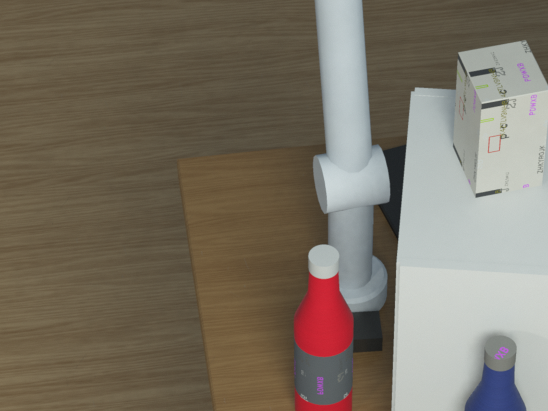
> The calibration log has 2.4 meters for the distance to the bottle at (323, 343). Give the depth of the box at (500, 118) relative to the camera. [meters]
2.24
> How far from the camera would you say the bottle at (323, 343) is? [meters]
2.4
